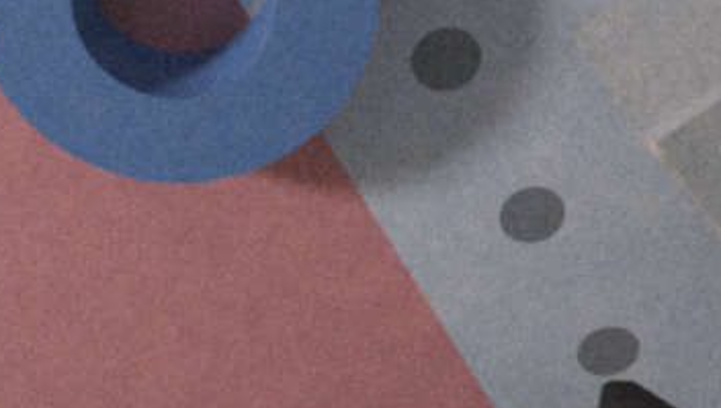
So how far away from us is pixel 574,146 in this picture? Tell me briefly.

About 21cm.

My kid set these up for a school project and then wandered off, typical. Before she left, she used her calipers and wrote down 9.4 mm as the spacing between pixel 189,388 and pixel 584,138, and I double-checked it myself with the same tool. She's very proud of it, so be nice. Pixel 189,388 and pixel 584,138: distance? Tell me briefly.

It looks closer to 9.4cm, so I'd double-check that 9.4 mm.

